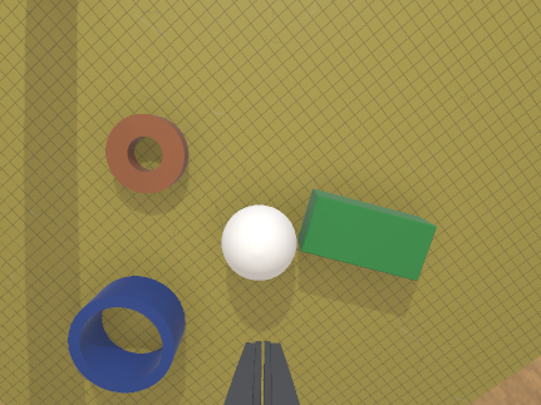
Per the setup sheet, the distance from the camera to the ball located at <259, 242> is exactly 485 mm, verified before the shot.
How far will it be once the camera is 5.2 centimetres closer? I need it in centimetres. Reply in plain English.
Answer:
Going by the figure you gave, it's 43.3 centimetres.
